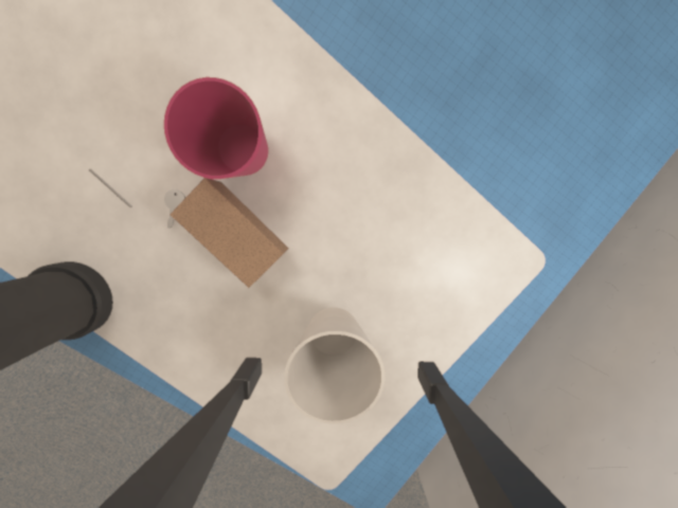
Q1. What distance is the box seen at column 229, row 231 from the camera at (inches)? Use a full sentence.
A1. The distance between the lens and the box seen at column 229, row 231 is 11.5 inches.

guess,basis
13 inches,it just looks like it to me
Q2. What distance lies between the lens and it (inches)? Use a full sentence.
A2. The camera depth at the box seen at column 229, row 231 is 11.5 inches.

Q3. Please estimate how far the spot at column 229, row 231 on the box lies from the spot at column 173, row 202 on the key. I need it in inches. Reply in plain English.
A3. Straight-line distance, the spot at column 229, row 231 on the box to the spot at column 173, row 202 on the key: 3.6 inches.

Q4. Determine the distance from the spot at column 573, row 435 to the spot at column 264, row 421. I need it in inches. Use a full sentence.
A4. In the real scene, the spot at column 573, row 435 and the spot at column 264, row 421 are separated by 16.3 inches, point to point.

